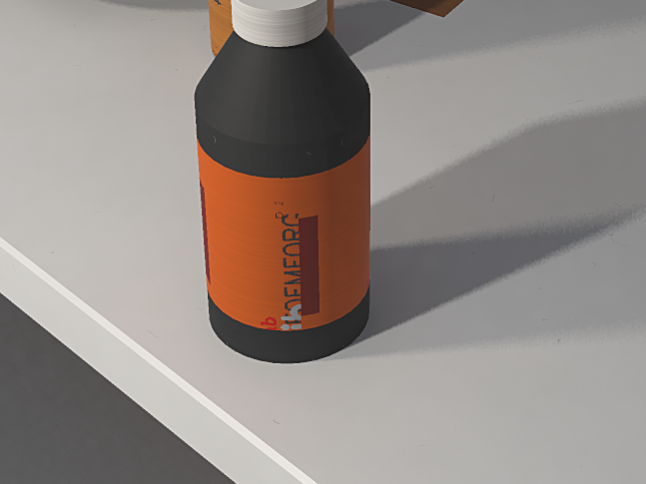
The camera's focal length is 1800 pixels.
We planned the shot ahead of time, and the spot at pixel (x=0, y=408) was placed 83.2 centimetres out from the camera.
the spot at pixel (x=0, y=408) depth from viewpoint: 83.2 centimetres
